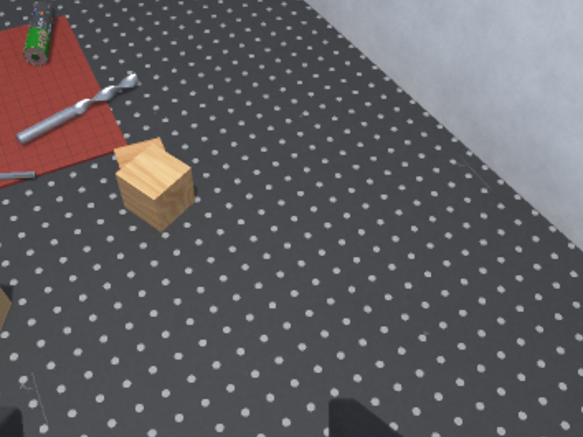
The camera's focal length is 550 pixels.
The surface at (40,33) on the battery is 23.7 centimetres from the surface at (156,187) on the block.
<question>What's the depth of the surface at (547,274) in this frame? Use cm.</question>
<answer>42 centimetres</answer>
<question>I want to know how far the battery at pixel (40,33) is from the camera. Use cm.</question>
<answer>51.7 centimetres</answer>
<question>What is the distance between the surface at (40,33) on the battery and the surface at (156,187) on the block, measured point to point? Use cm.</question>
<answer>23.7 centimetres</answer>
